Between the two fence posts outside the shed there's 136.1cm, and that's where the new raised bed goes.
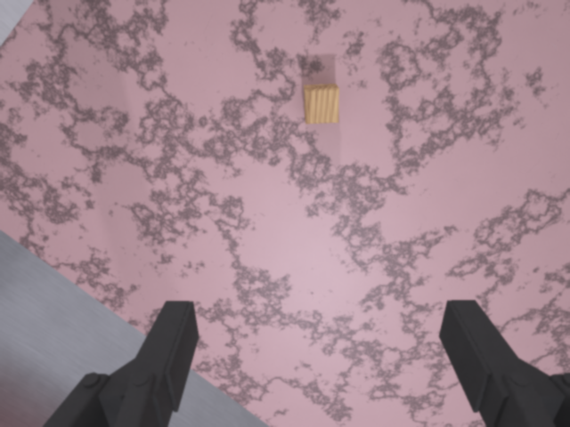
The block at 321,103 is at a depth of 34.7cm.
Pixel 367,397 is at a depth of 57.2cm.
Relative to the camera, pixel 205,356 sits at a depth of 53.9cm.
